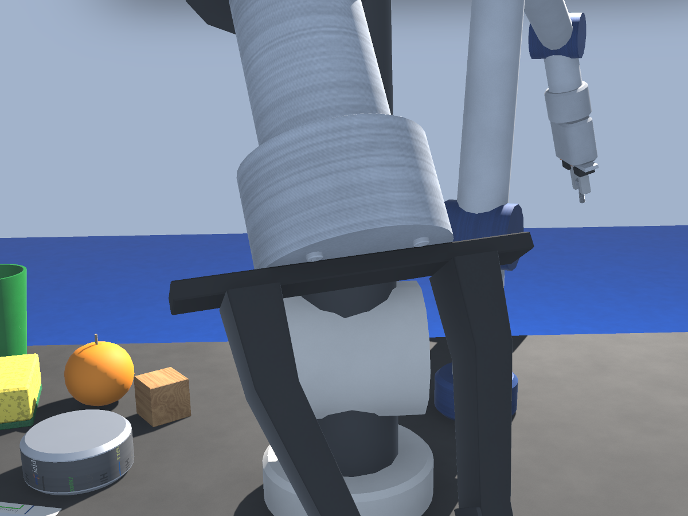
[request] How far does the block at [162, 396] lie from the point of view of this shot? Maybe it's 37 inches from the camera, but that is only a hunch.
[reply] 28 inches
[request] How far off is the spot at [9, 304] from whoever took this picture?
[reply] 32 inches
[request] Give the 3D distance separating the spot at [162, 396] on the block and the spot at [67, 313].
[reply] 120 inches
